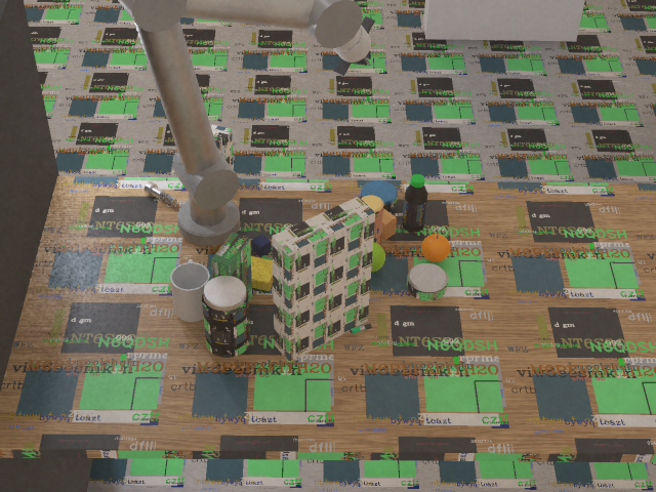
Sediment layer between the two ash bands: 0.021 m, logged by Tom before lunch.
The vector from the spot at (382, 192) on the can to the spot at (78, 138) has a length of 1.9 m.
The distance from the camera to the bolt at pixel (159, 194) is 2.4 m.
